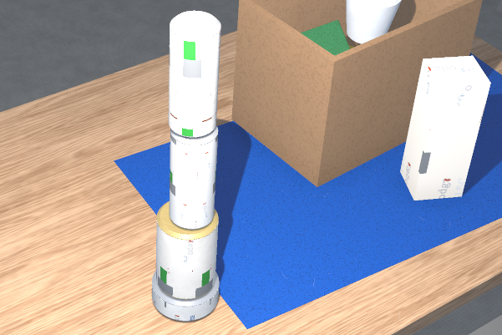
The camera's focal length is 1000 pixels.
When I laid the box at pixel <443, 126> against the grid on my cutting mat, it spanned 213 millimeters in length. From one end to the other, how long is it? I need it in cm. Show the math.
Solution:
Real span ≈ 21.3 cm, as given
No estimate is needed, so the answer is 21.3 cm.
